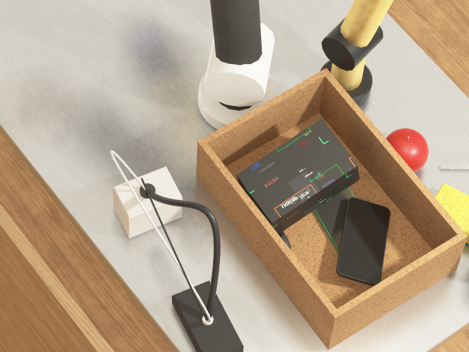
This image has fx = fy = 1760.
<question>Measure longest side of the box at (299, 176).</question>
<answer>0.6 feet</answer>
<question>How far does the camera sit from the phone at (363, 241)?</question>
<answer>9.5 feet</answer>
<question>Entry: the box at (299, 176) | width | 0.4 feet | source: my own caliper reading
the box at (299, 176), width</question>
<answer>0.4 feet</answer>
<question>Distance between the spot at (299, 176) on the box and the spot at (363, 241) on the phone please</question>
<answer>0.5 feet</answer>
